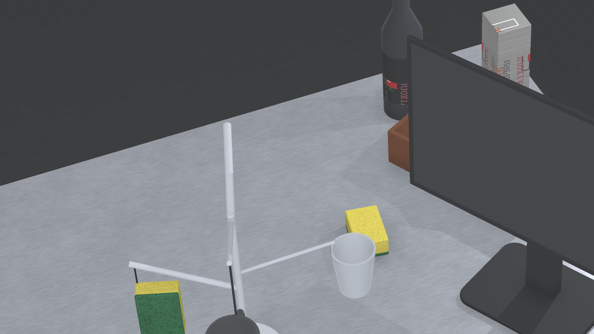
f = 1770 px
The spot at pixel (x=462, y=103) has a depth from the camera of 9.2 feet.
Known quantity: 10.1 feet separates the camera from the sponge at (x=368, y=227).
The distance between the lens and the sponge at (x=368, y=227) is 10.1 feet.
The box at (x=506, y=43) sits 10.6 feet from the camera.
